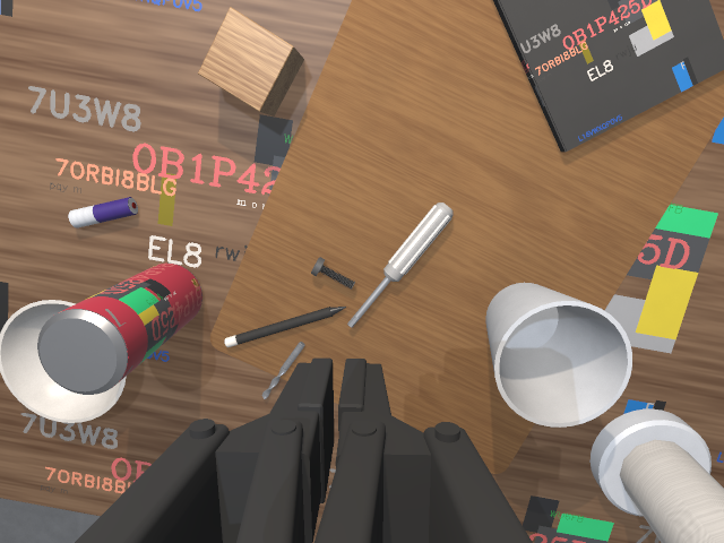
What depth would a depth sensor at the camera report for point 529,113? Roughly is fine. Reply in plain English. The camera is 15 inches from point 529,113.
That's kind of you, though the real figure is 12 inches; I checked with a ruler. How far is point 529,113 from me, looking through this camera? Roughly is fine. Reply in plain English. The depth is 12 inches.
